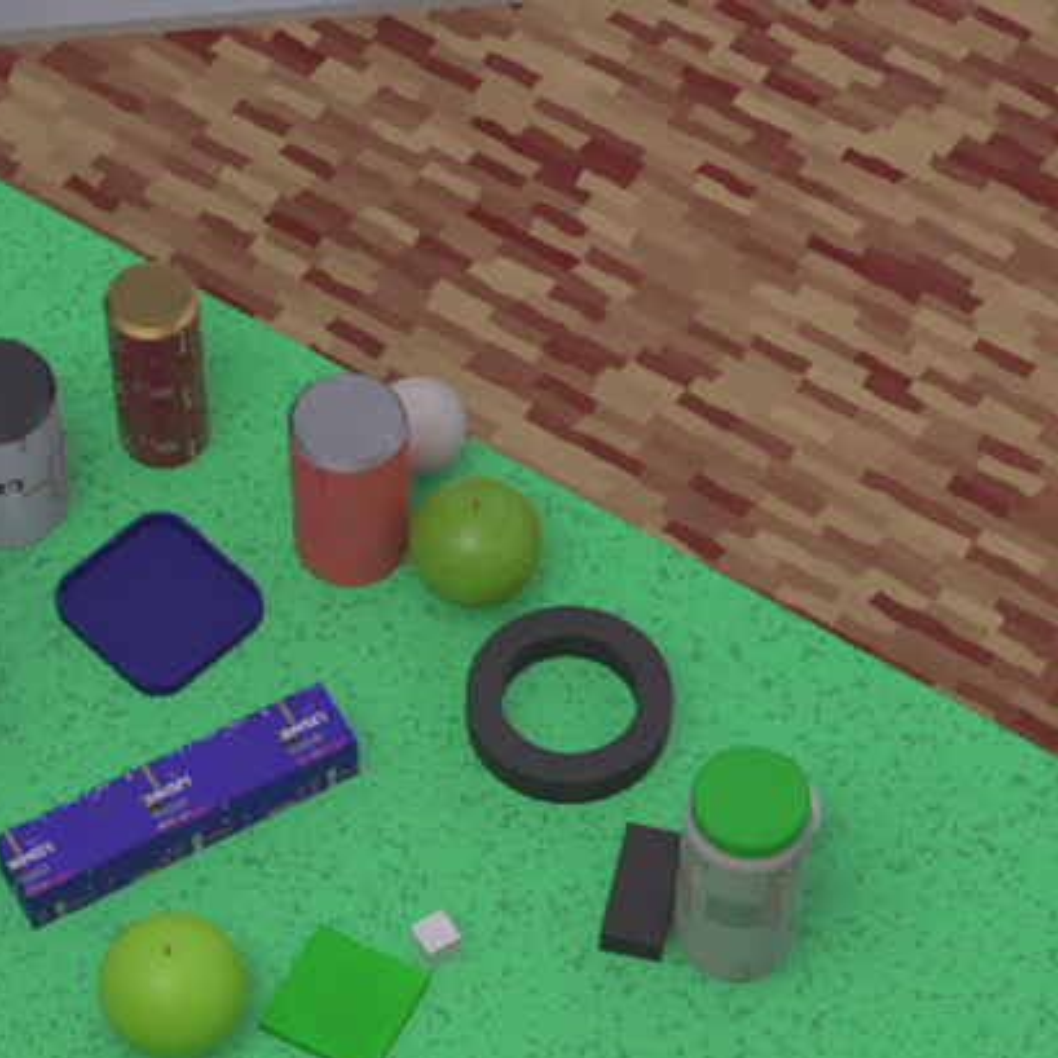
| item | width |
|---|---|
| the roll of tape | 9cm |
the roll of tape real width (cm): 9
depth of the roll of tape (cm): 186
